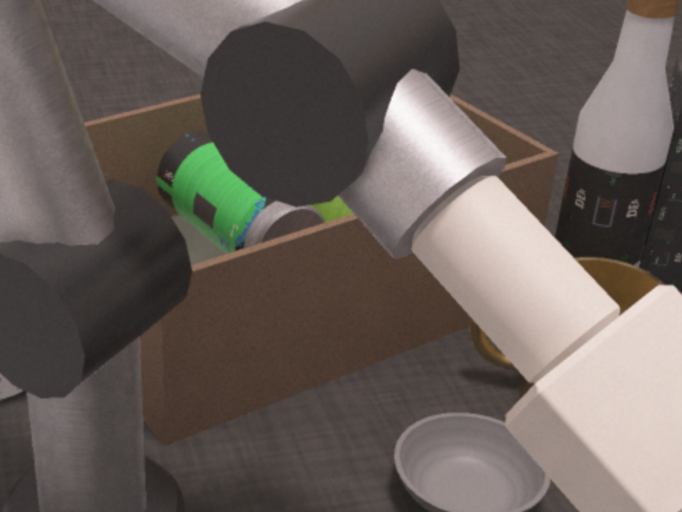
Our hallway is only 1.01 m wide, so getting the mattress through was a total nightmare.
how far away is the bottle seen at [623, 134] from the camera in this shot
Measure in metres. 0.76
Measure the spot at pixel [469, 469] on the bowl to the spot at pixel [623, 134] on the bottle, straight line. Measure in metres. 0.24
